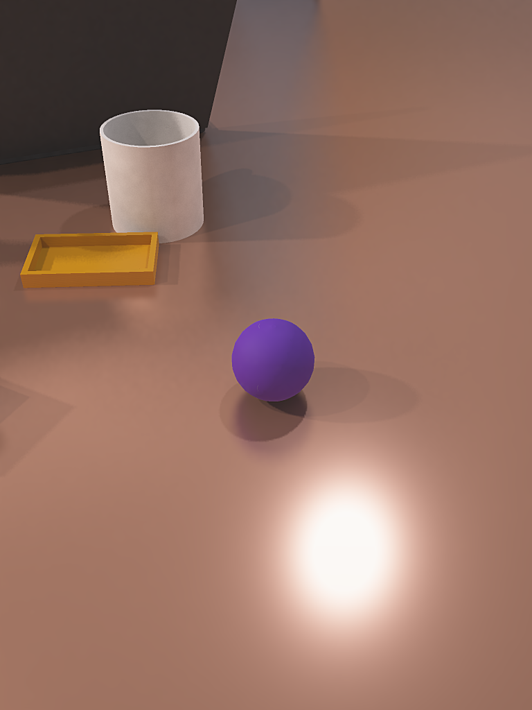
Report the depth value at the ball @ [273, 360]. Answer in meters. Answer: 0.459
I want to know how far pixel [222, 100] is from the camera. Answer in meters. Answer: 0.962
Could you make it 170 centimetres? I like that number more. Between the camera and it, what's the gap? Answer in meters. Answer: 0.962
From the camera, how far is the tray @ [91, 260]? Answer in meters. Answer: 0.634
